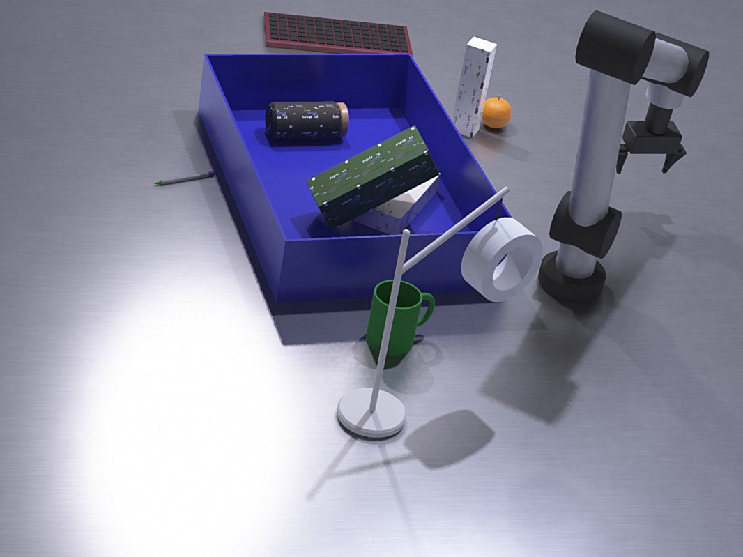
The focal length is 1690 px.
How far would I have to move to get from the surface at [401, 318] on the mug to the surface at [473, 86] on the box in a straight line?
73 cm
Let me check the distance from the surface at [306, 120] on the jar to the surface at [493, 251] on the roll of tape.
Approximately 78 cm.
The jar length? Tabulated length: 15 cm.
No need to estimate: it's 15 cm.
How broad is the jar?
7 cm wide.
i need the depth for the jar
302 cm.
